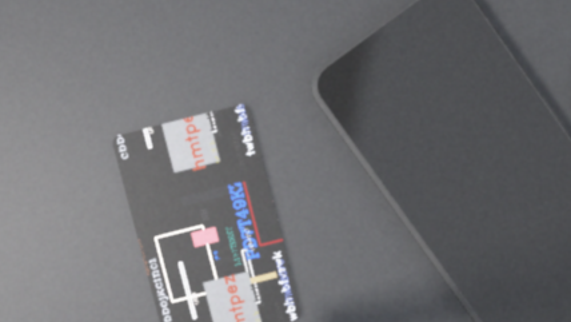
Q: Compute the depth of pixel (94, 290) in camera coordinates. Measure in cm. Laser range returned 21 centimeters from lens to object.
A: 21
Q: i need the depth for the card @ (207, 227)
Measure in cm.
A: 20.8
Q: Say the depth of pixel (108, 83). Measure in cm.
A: 20.9
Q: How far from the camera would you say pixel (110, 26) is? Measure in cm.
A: 20.9
